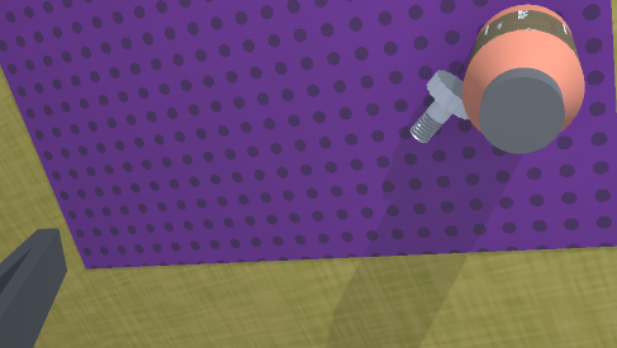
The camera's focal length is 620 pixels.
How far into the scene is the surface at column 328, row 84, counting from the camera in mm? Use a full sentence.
The z-distance from the camera to the surface at column 328, row 84 is 358mm.

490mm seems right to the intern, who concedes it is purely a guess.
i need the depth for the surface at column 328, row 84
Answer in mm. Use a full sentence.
The surface at column 328, row 84 sits 358mm from the camera.

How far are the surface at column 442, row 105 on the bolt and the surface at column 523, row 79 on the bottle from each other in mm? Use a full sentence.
The direct distance between the surface at column 442, row 105 on the bolt and the surface at column 523, row 79 on the bottle works out to 86mm.

